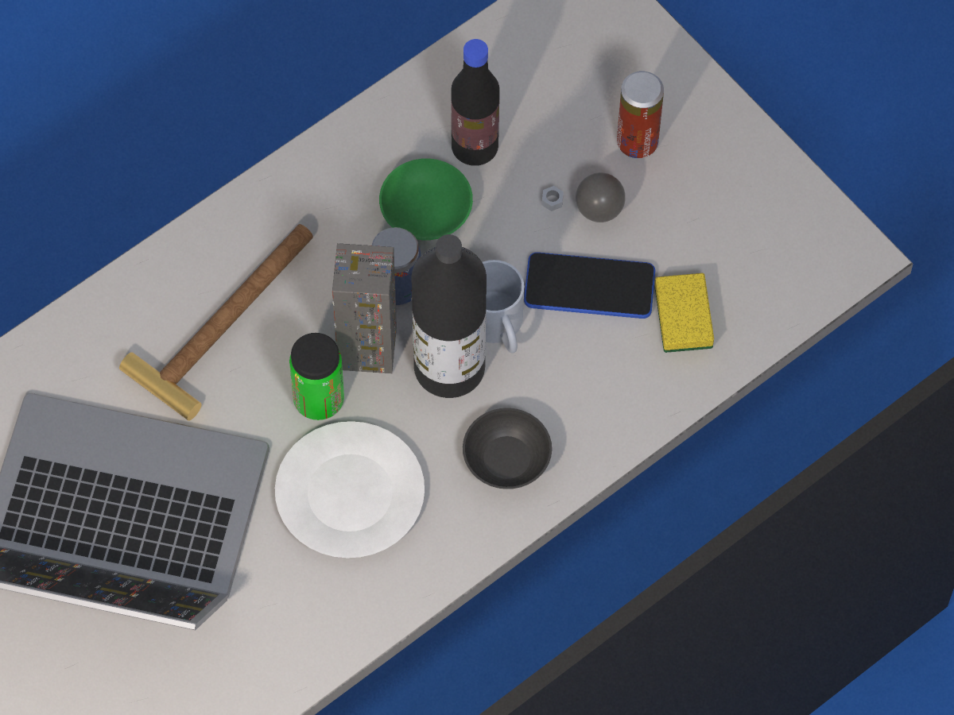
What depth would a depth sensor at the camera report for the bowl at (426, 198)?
The distance from the camera to the bowl at (426, 198) is 4.2 m.
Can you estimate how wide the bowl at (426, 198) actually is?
The true width of the bowl at (426, 198) is 0.11 m.
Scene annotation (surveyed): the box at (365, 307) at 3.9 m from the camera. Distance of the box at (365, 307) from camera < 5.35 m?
yes
